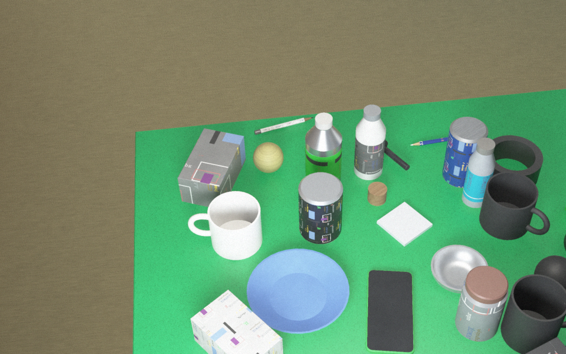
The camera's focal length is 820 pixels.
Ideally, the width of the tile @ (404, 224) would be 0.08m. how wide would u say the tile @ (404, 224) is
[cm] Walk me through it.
Depth: about 142.4 cm
Opposite edges: (390, 212), (418, 235)
Apparent size = sqrt((418 - 390)^2 + (235 - 212)^2) = 36 px
Physical size = depth * apparent size / focal length = 142.4 * 36 / 820 = 6.3 cm
